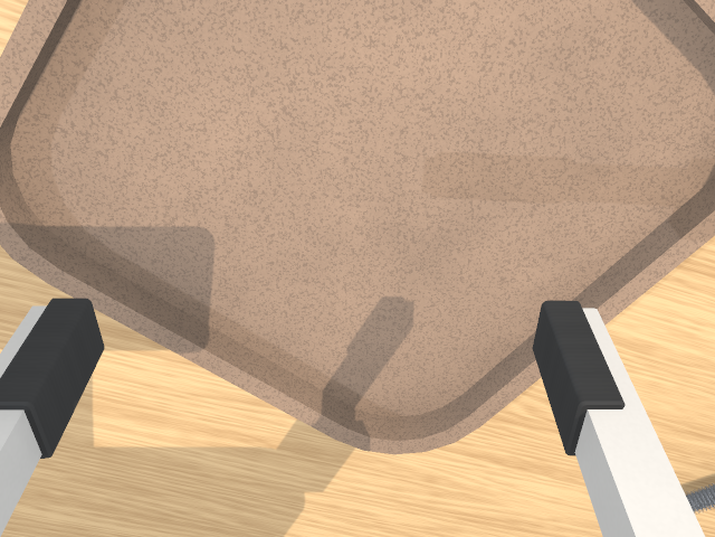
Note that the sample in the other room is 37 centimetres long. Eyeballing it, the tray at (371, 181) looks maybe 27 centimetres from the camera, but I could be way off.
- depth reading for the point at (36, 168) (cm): 20
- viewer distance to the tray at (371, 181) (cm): 20
